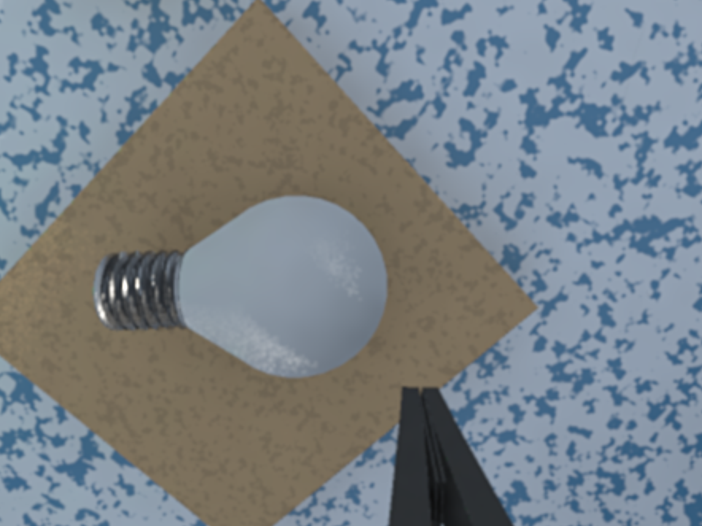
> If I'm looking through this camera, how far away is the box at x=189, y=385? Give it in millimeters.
201 millimetres.
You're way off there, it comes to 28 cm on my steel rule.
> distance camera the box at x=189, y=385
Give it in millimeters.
280 millimetres.
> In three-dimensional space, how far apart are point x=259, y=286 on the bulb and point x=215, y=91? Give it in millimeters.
112 millimetres.
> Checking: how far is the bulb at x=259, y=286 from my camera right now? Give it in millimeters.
184 millimetres.
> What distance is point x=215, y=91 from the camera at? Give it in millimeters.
241 millimetres.
